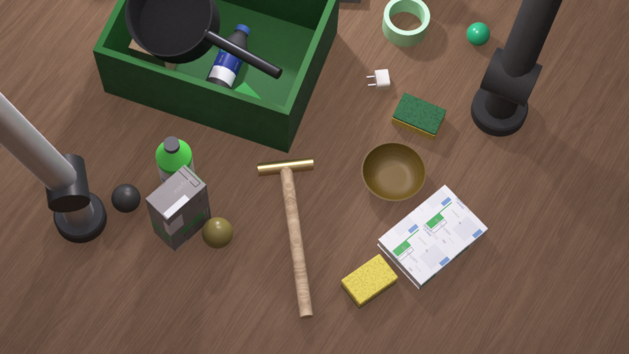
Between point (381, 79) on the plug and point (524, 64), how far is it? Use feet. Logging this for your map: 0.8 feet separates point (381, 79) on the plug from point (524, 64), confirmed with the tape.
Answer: 0.8 feet
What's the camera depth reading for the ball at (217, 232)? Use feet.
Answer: 5.5 feet
